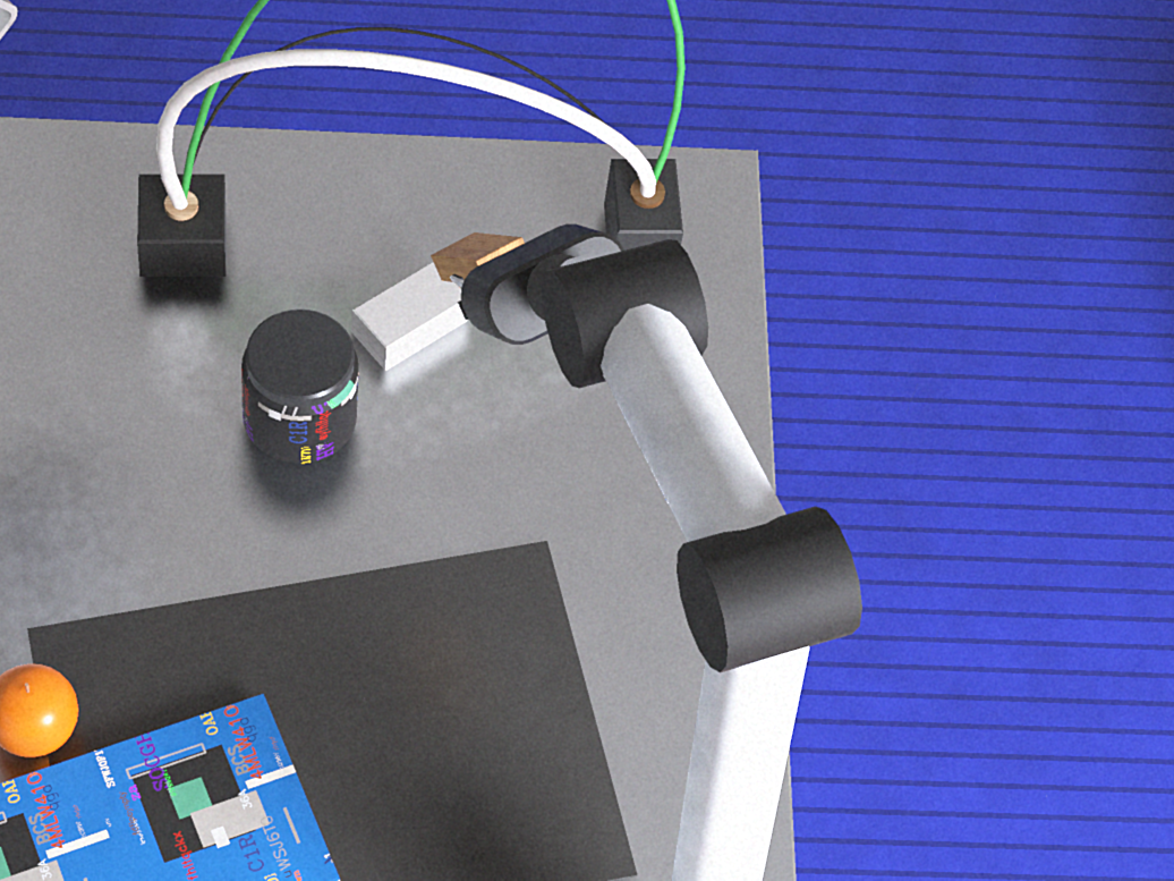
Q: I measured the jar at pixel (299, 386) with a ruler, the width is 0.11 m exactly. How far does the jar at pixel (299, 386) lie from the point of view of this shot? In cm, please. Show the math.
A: Real size = 11.0 cm (your figure)
Endpoints: (241, 386), (357, 386)
Size in pixels = 357 - 241 = 116 px
Focal length: about 2870 px
Distance from the camera = focal length * real size / size in pixels = 2870 * 11.0 / 116 = 272.2 cm
